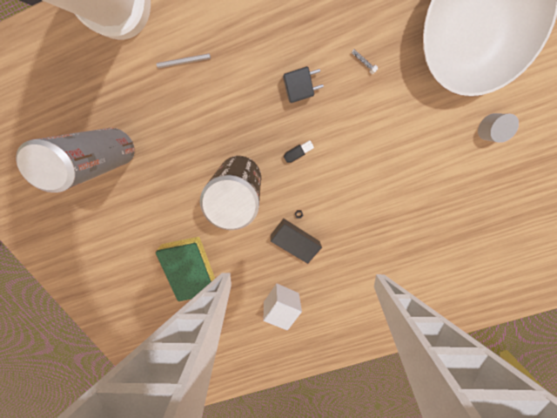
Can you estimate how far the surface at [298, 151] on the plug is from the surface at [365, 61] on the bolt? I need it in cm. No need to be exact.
approx 14 centimeters

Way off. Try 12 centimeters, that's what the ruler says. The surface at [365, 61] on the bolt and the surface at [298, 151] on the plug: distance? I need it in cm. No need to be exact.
Straight line: 12 centimeters.

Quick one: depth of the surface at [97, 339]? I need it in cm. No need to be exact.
The camera is 43 centimeters from the surface at [97, 339].

